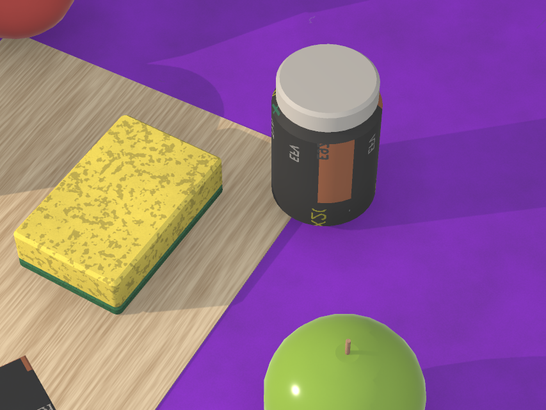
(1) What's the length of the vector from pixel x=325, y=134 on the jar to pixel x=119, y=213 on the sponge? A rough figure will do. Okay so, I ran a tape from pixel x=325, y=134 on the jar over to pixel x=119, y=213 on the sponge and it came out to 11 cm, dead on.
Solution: 11 cm
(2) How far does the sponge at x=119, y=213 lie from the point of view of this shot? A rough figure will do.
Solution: 71 cm
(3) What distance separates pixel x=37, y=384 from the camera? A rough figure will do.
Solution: 45 cm
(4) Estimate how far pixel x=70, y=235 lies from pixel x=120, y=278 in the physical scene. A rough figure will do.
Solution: 4 cm
